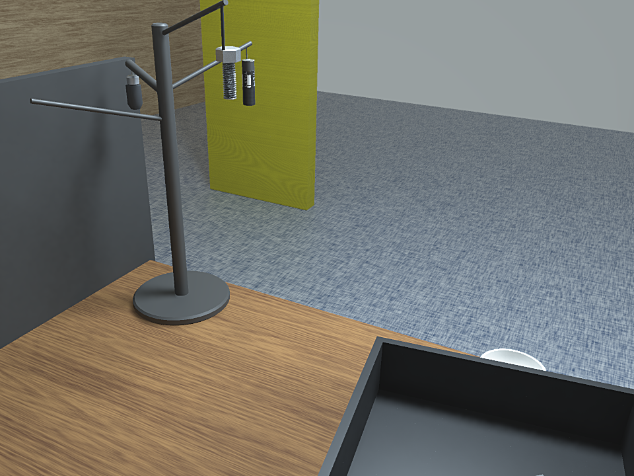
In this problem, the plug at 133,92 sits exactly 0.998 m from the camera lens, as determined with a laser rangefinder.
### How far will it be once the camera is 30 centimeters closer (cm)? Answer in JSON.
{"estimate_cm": 69.8}

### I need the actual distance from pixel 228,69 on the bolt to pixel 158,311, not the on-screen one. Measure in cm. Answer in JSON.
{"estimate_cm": 44.4}

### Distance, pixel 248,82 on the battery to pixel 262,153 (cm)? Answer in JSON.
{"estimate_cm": 244.7}

